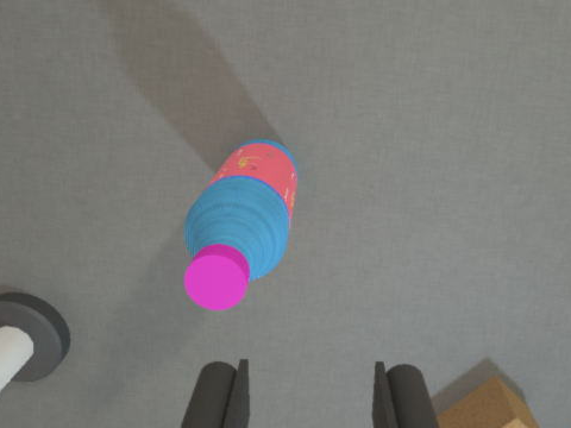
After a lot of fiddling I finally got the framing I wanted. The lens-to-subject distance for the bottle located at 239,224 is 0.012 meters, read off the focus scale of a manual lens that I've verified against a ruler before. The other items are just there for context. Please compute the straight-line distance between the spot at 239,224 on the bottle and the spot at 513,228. 0.276 meters.
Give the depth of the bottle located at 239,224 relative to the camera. I think there's been a mix-up: it looks like 0.263 meters, not 0.012 meters.
